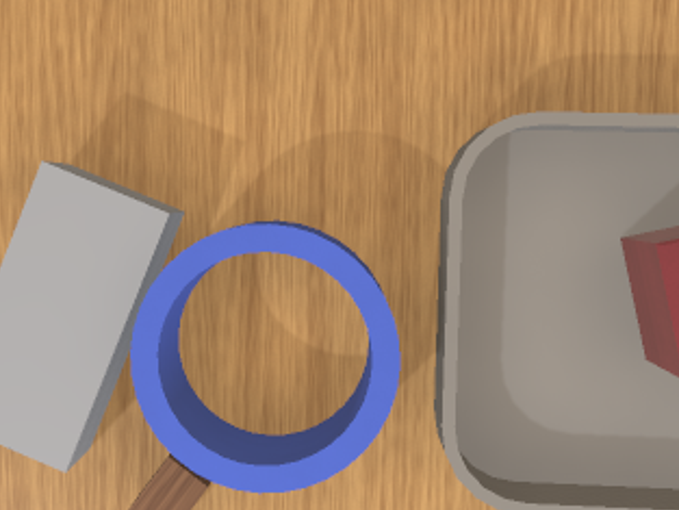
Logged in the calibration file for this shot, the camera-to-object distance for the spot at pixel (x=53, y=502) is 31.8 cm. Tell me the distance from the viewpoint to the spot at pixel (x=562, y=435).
approximately 31.4 cm
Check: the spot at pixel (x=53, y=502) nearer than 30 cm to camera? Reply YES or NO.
NO
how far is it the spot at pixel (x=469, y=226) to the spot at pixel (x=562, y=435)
approximately 6.7 cm
